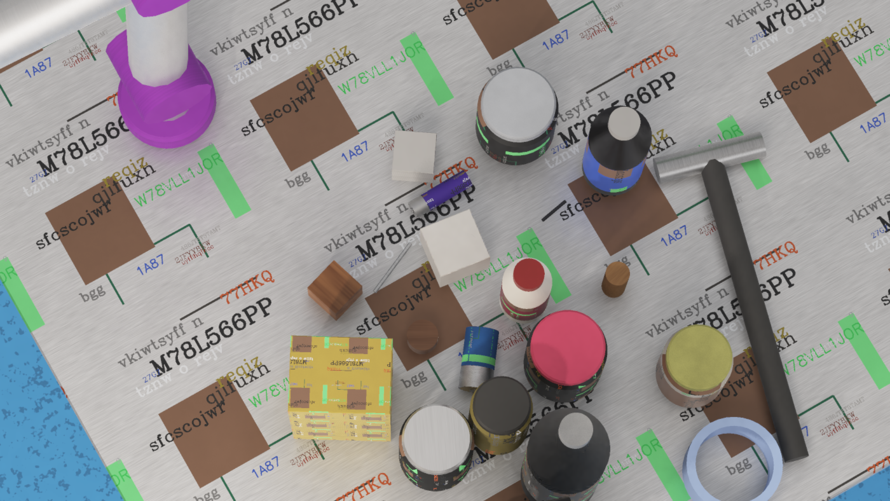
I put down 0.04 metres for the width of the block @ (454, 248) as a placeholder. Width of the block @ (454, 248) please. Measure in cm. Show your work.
Depth ~ 304.1 cm
Edges: (428, 258), (481, 237)
Span in the image = sqrt((481 - 428)**2 + (258 - 237)**2) = 57 px
Focal length ~ 3100 px
Real span = depth * span in the image / focal length = 304.1 * 57 / 3100 = 5.6 cm
